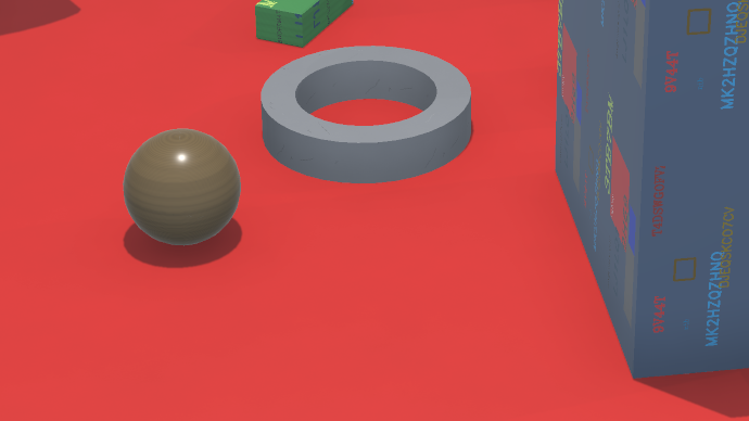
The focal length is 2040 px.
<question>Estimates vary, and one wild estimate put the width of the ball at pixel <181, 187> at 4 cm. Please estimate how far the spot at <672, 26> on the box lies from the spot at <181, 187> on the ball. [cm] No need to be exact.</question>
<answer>27 cm</answer>
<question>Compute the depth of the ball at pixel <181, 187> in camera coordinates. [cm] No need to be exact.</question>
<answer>97 cm</answer>
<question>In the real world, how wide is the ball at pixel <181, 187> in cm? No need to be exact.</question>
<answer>6 cm</answer>
